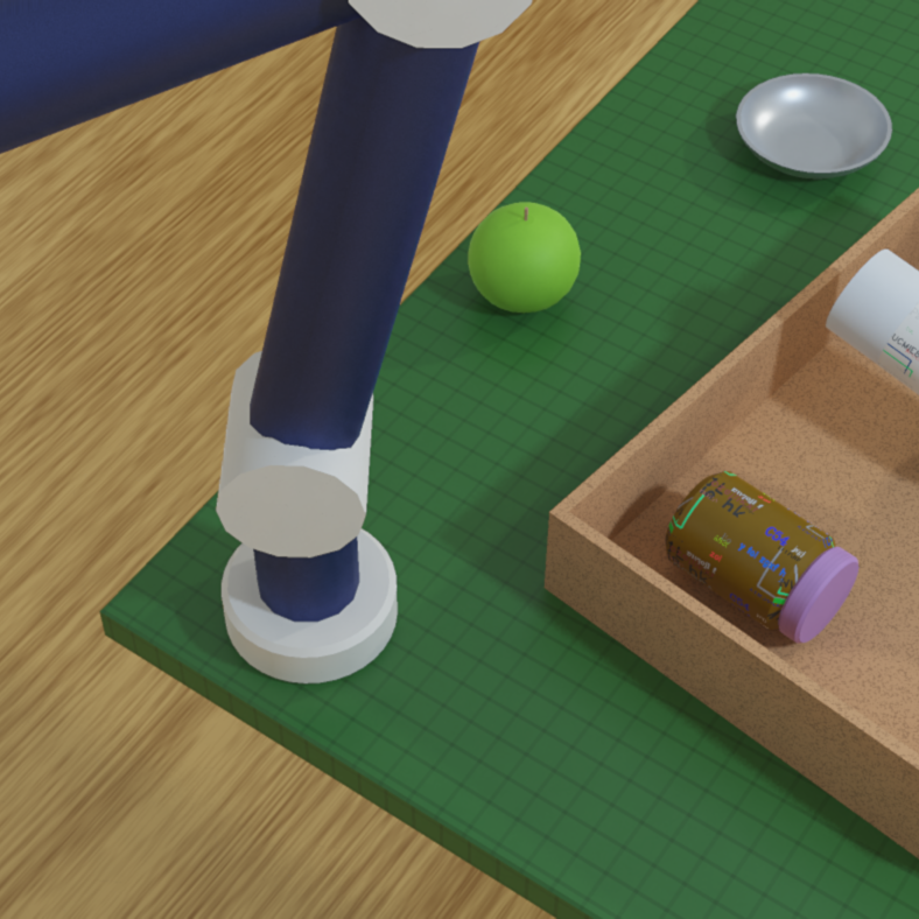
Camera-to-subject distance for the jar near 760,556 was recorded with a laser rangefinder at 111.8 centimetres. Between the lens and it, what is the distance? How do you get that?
Depth = 111.8 cm (from the question)
There's nothing to calculate: the depth is 111.8 cm.
